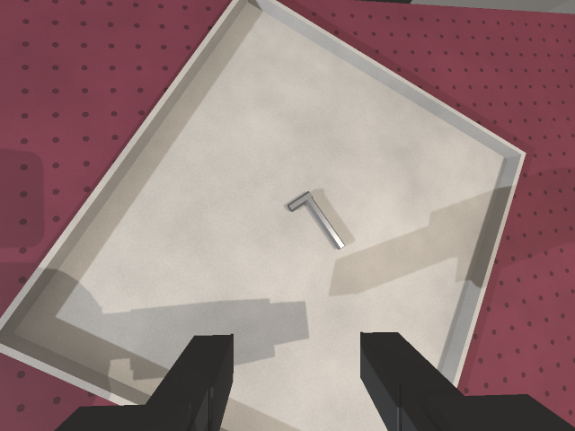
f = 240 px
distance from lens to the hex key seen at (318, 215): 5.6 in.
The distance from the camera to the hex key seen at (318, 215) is 5.6 in.
